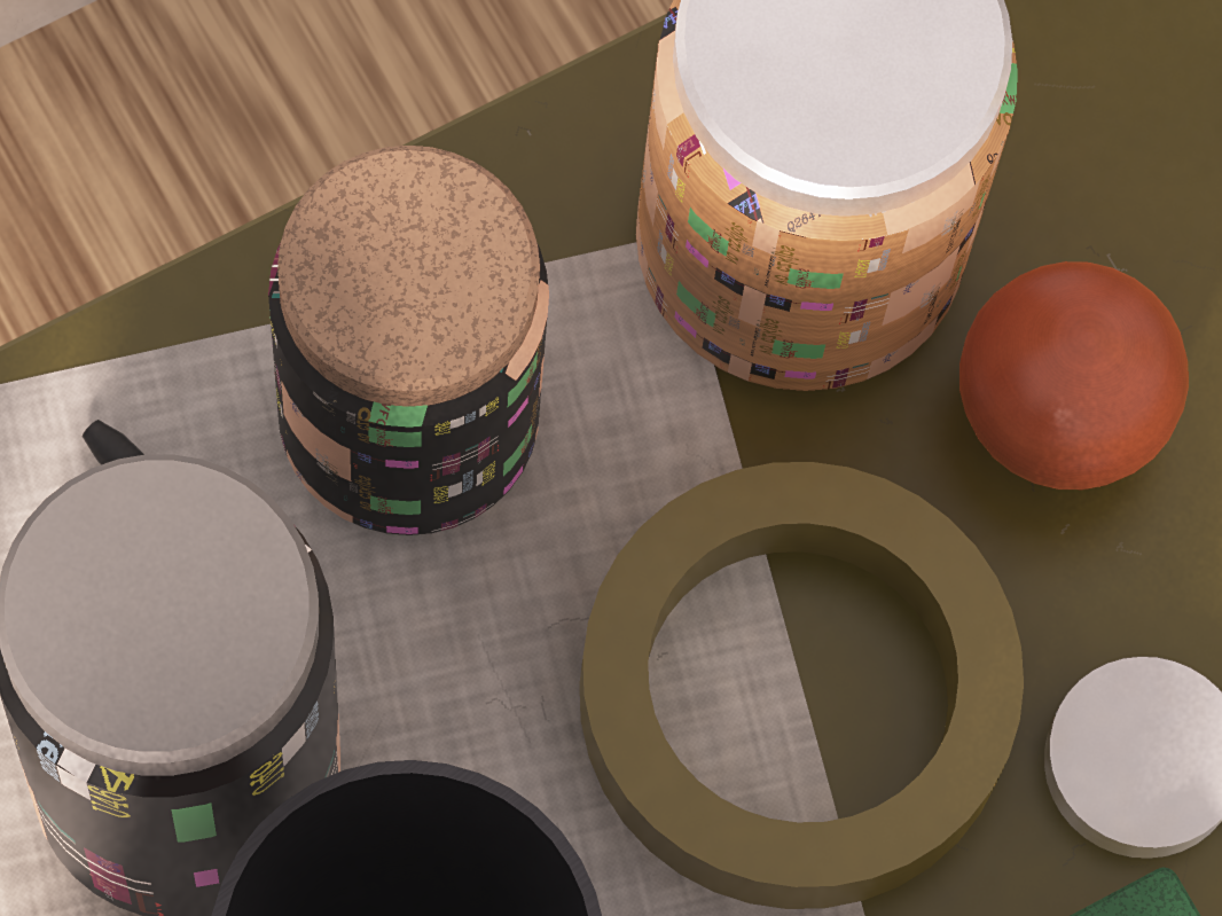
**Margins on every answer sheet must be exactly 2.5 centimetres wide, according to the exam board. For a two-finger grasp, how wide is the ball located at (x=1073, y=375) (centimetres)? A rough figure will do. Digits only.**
6

